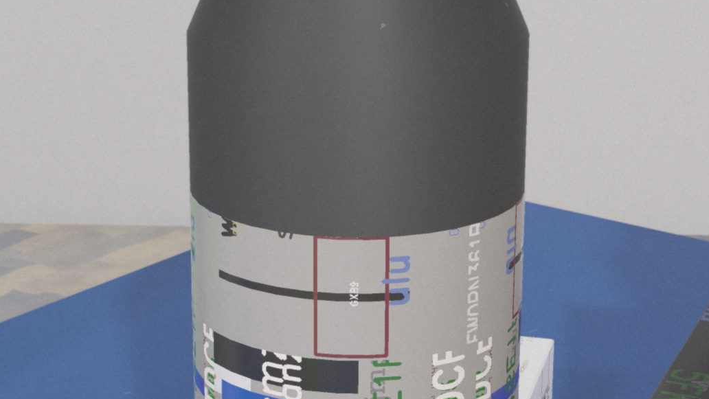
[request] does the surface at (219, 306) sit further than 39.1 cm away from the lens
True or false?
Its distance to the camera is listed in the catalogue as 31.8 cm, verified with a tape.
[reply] false
